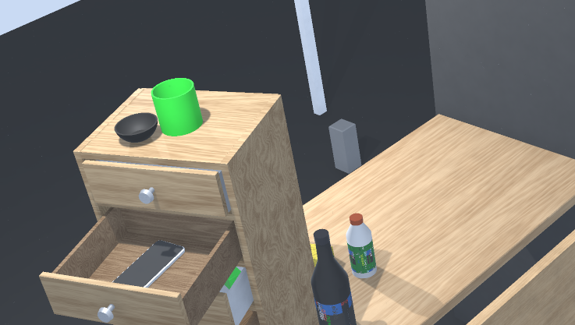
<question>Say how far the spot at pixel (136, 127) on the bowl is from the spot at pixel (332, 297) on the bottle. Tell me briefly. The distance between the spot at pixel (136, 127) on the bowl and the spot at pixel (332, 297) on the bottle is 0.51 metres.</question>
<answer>I get 0.51 metres.</answer>
